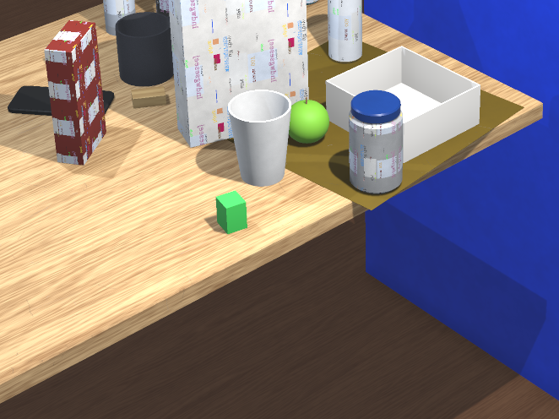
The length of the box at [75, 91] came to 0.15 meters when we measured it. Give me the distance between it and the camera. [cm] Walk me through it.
True span ≈ 15.0 cm (given)
Edge pixels: (68, 21), (82, 165)
Span in pixels = √((82 - 68)² + (165 - 21)²) = 145 px
Focal length ≈ 1510 px
Depth = focal length × true span / span in pixels = 1510 × 15.0 / 145 = 156.2 cm
